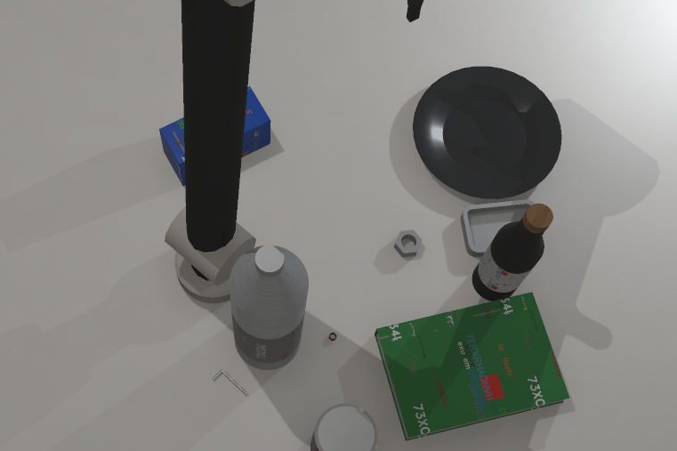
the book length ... 21.6 cm
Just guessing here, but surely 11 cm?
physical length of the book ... 21.6 cm
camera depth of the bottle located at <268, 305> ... 106.2 cm
